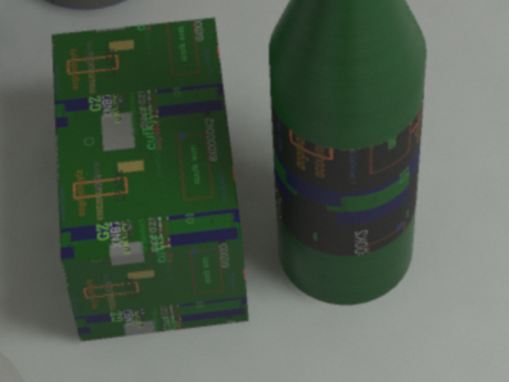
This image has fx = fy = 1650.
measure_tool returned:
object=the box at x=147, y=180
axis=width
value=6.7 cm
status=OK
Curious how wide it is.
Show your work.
Real size ~ 6.7 cm (as stated)
There's nothing to calculate: the width is 6.7 cm.
